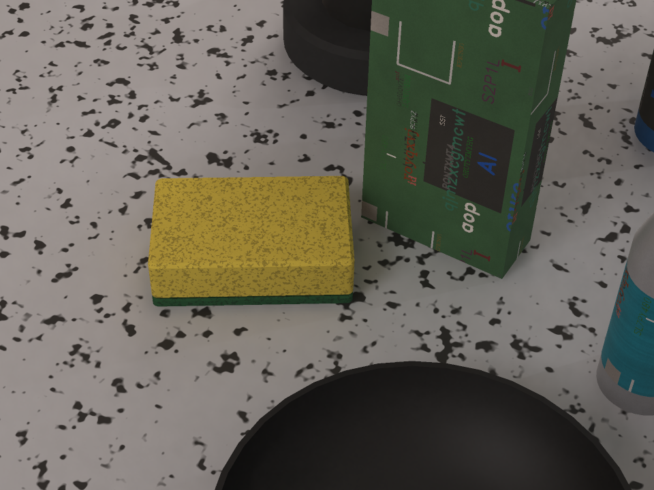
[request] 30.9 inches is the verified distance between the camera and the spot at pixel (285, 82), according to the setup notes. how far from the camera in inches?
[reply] 30.9 inches.
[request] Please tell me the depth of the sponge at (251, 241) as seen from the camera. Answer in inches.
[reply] 25 inches.
